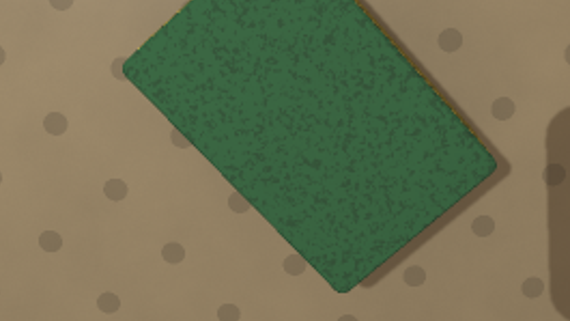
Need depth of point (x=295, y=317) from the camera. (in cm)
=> Depth: 30.6 centimeters.
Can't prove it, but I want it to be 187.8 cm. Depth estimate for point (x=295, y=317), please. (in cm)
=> It's about 30.6 centimeters away.
